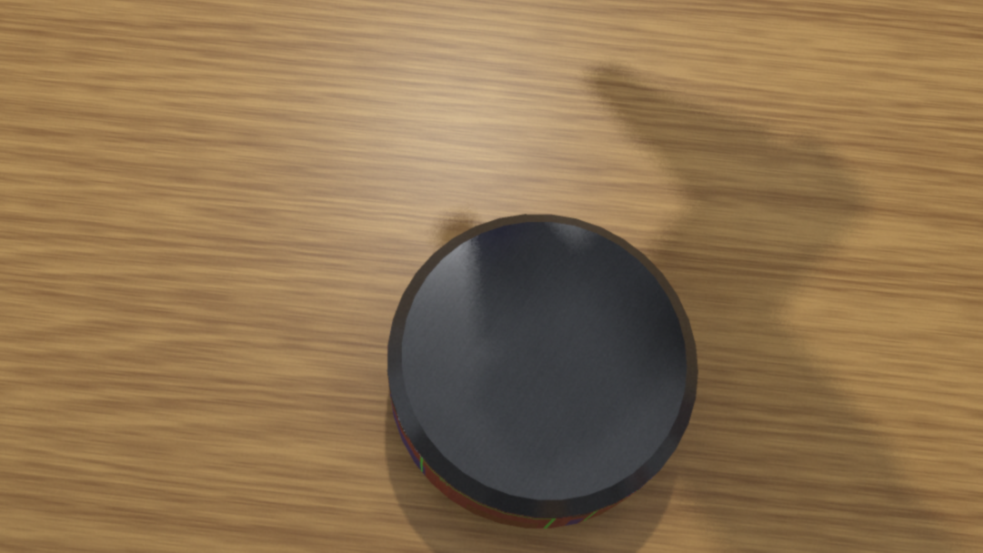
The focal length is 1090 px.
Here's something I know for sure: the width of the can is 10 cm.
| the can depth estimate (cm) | 35 |
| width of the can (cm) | 10 |
